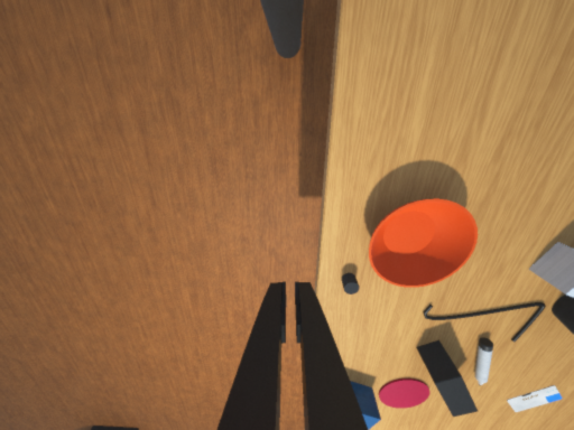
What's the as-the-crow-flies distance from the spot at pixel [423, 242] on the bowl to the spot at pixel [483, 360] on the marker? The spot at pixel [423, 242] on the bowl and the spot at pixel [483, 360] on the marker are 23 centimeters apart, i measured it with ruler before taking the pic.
23 centimeters
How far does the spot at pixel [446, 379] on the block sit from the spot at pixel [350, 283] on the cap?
18.5 centimeters
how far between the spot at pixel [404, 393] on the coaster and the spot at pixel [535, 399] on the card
22.2 centimeters
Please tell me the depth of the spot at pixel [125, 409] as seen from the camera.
156.7 centimeters
